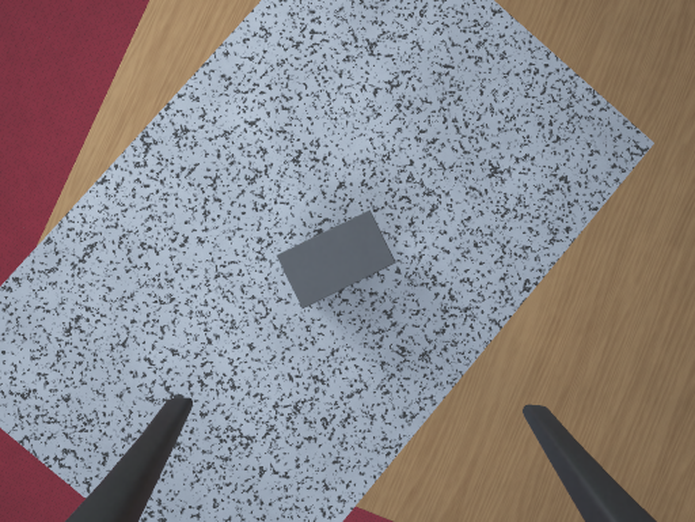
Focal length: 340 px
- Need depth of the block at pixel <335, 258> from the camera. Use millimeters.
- 219 mm.
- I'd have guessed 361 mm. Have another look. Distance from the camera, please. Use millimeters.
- 219 mm.
